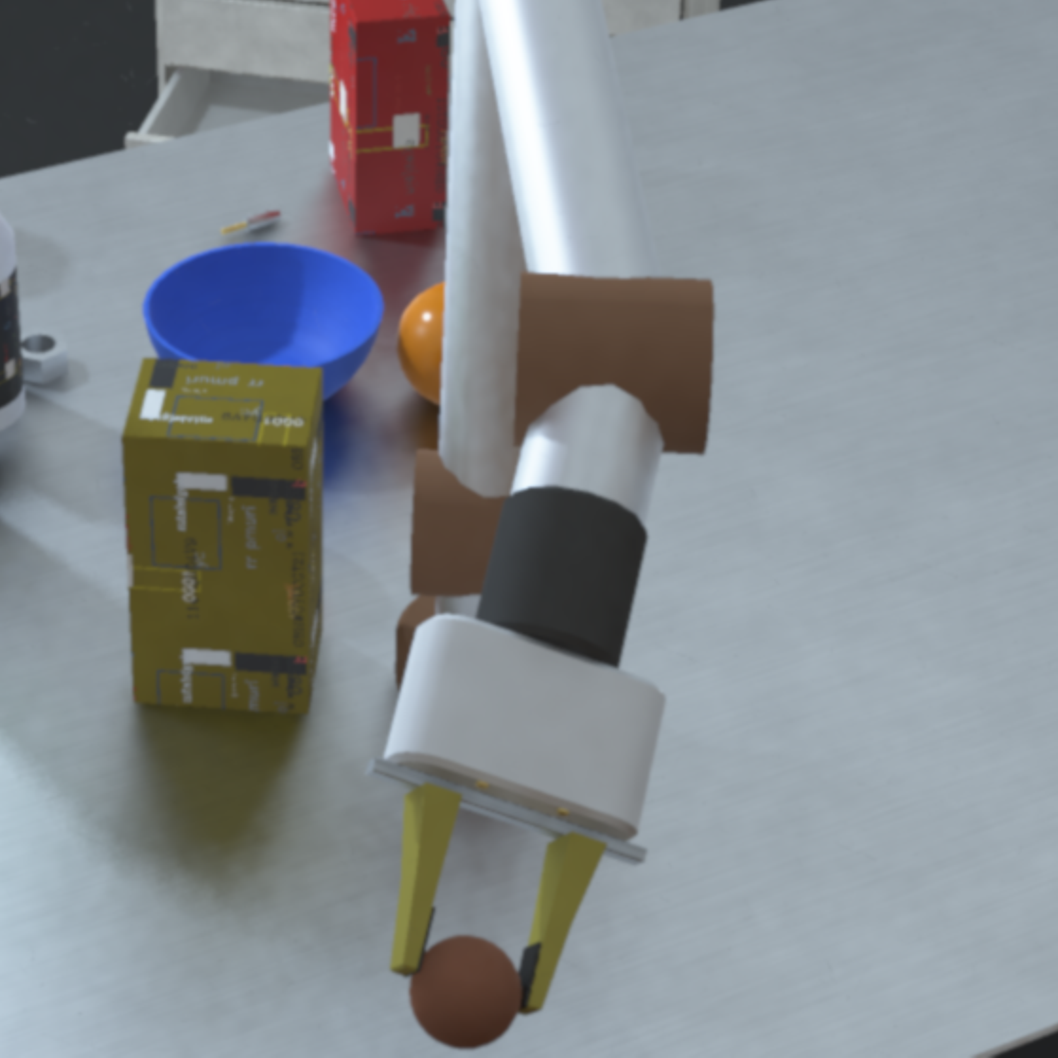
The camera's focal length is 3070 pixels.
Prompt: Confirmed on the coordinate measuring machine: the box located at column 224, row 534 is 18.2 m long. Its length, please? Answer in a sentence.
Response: I think there's been a mix-up: it looks like 18.2 cm, not 18.2 m.

